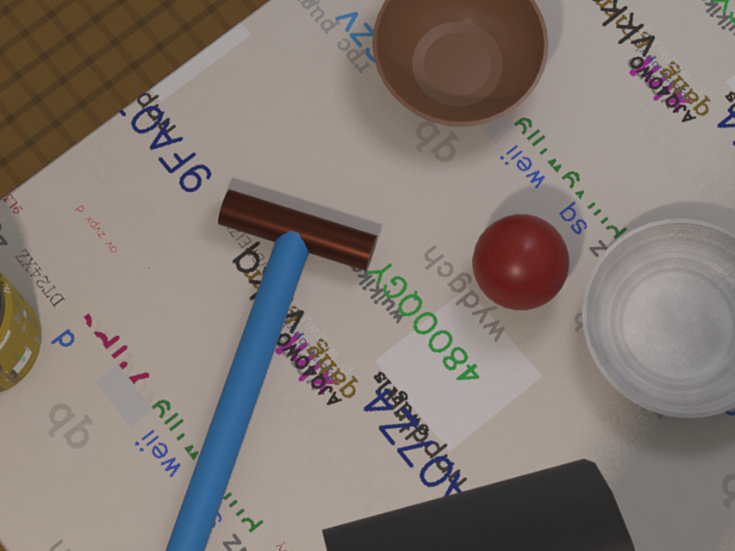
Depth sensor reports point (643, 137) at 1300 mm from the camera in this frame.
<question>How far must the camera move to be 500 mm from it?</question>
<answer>800 mm</answer>
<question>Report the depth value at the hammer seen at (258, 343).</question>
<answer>1229 mm</answer>
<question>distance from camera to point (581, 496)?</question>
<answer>527 mm</answer>
